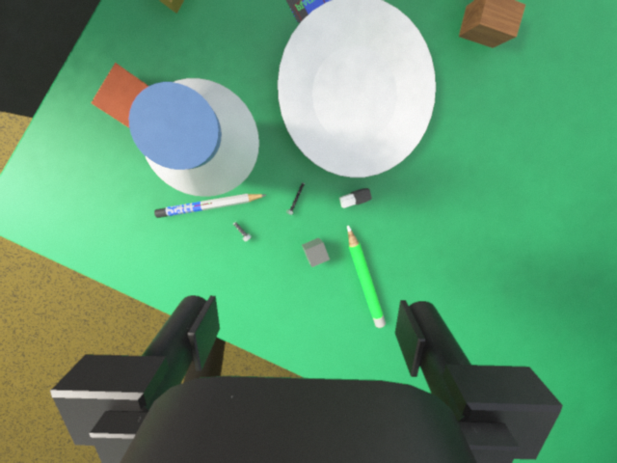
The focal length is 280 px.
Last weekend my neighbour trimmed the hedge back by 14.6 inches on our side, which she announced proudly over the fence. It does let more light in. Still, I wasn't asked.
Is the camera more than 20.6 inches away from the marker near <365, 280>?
Nope.

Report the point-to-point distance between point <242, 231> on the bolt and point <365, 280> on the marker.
6.2 inches.

